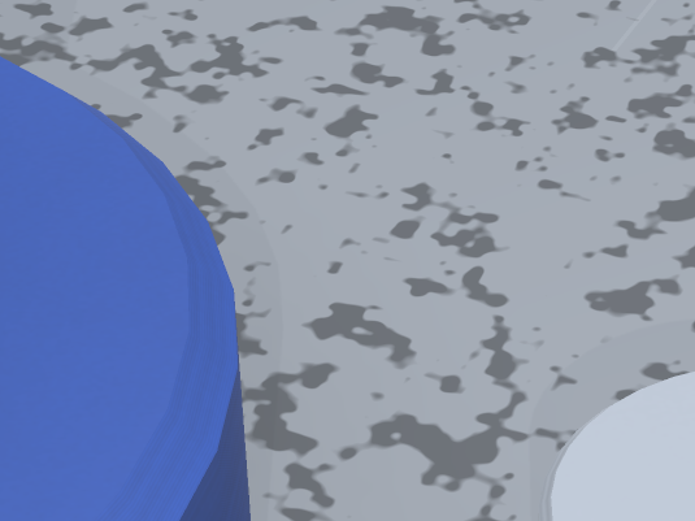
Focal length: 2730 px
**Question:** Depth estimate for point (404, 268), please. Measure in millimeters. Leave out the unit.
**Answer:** 311

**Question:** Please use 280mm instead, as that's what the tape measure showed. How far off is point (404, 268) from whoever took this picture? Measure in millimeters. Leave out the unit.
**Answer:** 280

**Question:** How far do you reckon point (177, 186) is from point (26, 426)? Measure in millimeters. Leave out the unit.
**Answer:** 40

